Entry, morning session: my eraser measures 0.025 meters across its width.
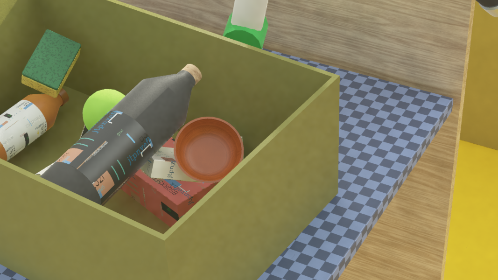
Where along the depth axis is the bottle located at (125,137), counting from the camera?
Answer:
1.39 meters
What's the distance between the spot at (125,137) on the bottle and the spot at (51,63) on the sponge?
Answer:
0.34 meters
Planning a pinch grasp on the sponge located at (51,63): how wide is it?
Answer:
0.07 meters
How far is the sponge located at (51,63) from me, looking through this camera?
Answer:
1.66 meters
